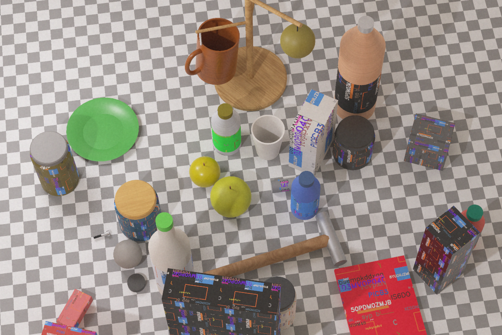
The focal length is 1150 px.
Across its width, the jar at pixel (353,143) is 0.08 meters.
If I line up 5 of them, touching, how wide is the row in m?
0.4 meters

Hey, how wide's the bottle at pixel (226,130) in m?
0.06 meters

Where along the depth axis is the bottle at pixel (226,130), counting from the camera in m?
2.3 meters

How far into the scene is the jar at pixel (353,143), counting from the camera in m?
2.29 meters

